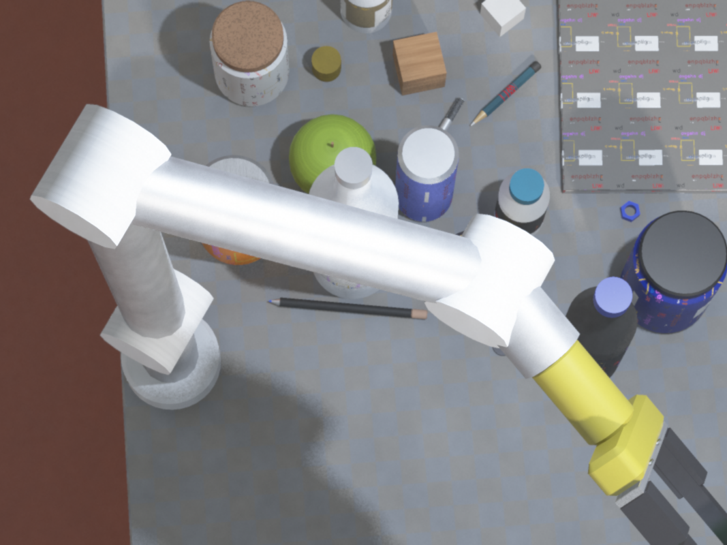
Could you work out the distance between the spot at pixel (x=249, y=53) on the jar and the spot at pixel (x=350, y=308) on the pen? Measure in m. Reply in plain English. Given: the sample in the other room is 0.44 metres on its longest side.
Going straight from the spot at pixel (x=249, y=53) on the jar to the spot at pixel (x=350, y=308) on the pen covers 0.25 metres.
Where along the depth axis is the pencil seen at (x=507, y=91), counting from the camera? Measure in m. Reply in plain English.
The pencil seen at (x=507, y=91) sits 2.25 metres from the camera.
